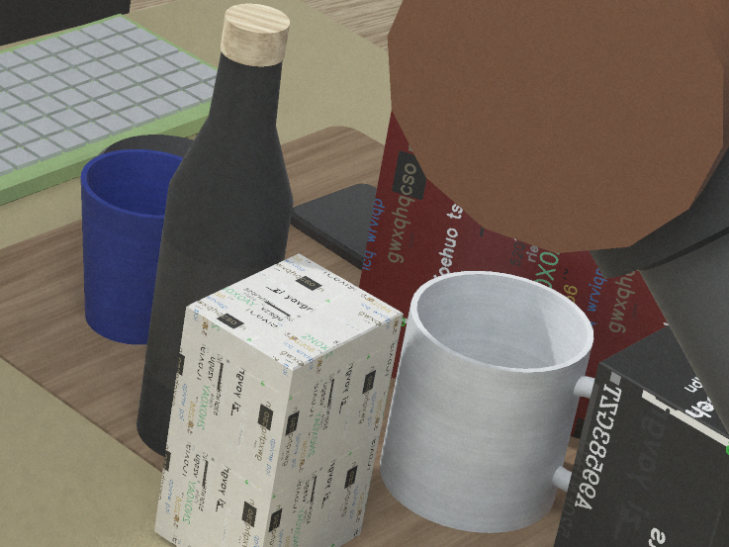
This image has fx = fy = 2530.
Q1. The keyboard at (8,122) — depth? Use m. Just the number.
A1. 1.485

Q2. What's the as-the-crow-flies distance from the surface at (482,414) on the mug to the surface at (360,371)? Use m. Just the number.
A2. 0.083

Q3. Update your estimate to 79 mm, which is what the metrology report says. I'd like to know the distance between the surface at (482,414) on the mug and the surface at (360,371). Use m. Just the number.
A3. 0.079

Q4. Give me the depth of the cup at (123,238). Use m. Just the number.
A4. 1.234

